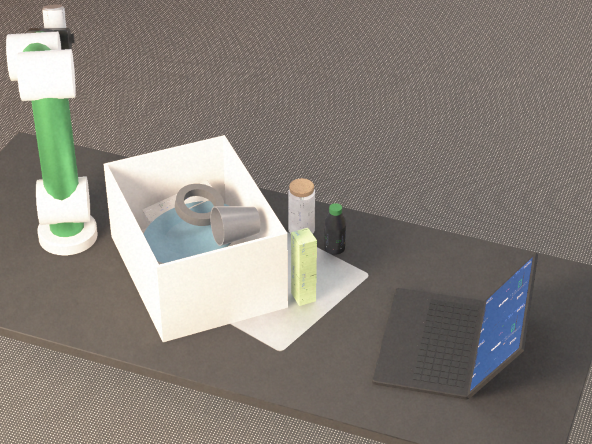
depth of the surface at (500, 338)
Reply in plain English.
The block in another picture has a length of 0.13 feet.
Maybe 9.8 feet.
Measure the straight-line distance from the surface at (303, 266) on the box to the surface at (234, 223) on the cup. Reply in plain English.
Approximately 0.6 feet.
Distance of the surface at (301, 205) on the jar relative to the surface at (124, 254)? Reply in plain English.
Somewhere around 1.4 feet.
